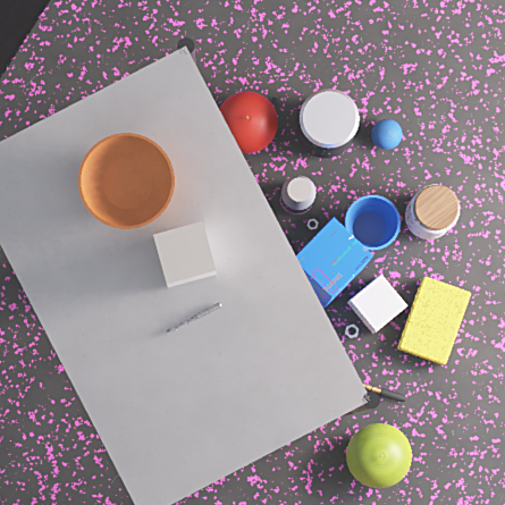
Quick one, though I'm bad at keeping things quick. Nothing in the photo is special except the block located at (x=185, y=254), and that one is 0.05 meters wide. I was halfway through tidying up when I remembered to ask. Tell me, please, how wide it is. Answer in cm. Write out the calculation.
Physical span ~ 5.0 cm, as given
There's nothing to calculate: the width is 5.0 cm.
